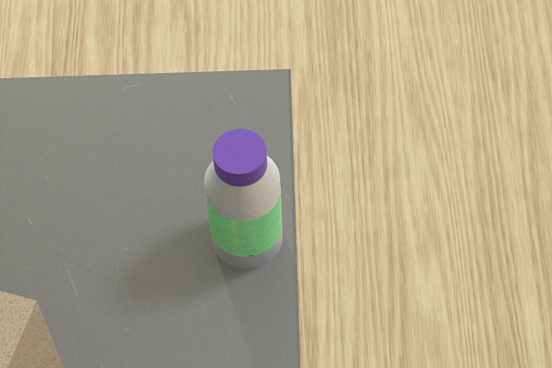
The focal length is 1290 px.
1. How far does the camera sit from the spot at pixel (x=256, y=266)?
77.6 cm
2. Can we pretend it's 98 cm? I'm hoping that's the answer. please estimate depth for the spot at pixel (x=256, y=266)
77.6 cm
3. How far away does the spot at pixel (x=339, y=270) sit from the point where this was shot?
162.1 cm
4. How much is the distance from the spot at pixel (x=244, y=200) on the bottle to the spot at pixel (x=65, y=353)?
14.2 cm
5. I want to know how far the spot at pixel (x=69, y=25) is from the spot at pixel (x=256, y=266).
113.9 cm
